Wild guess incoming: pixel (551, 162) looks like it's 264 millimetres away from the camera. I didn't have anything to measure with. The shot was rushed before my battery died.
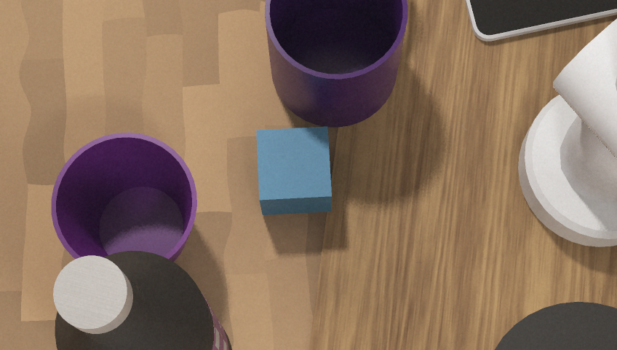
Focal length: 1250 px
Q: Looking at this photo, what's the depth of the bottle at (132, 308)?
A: Its depth is about 529 millimetres.
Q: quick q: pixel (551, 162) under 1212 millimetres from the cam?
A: yes
